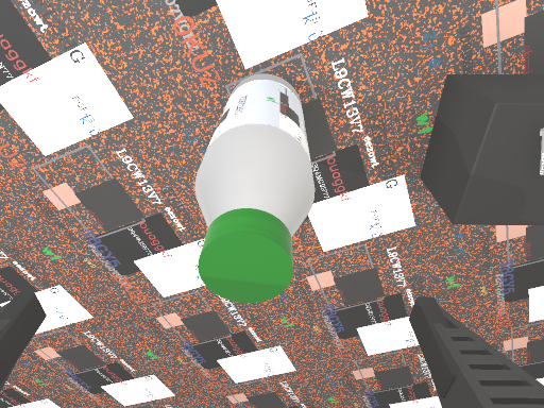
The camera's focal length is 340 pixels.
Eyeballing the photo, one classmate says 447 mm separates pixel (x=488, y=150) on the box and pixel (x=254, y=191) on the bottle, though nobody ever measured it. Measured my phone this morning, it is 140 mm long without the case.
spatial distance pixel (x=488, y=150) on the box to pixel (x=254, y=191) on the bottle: 137 mm
